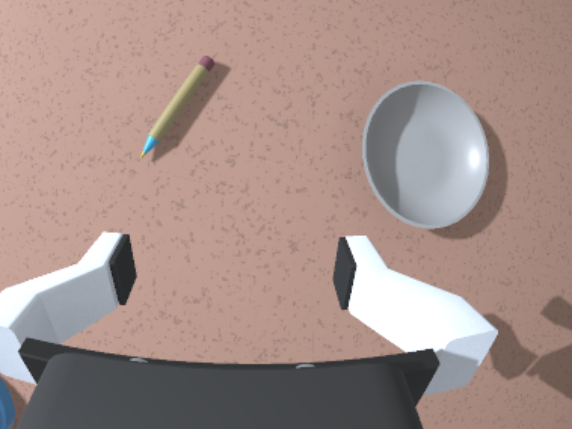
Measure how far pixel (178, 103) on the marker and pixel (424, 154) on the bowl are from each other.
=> The distance is about 209 millimetres.
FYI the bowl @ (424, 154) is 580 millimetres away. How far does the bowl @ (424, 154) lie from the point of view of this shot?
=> The depth is 580 millimetres.
